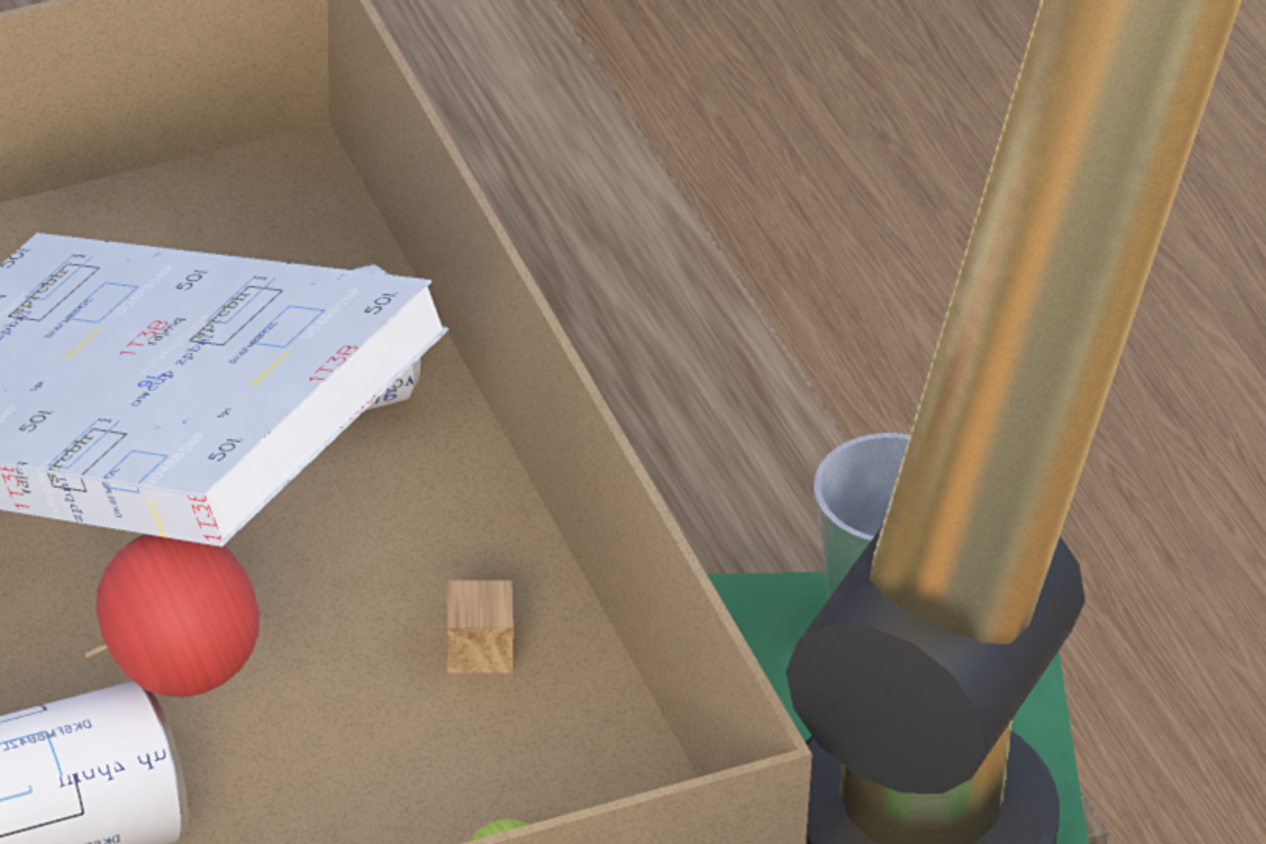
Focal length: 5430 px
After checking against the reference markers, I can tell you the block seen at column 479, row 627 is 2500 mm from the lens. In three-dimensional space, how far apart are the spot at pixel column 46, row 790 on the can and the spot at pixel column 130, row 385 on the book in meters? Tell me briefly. Straight line: 0.19 m.
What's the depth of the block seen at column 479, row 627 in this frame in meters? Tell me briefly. According to the information above, 2.5 m.
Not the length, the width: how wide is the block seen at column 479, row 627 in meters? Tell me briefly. 0.03 m wide.
